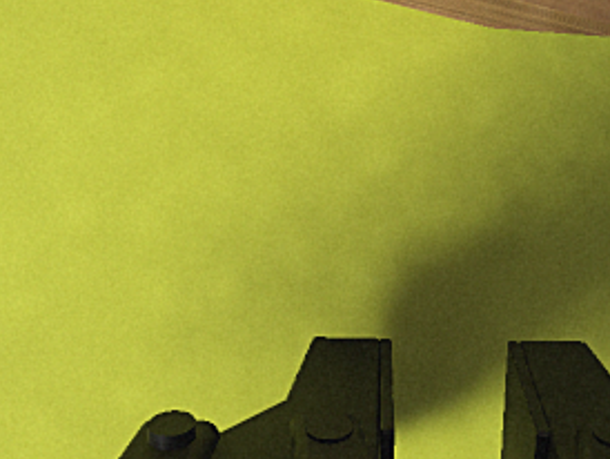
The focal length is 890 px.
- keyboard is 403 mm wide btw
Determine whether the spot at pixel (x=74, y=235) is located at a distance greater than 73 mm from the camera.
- yes
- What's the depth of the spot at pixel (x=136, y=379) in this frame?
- 113 mm
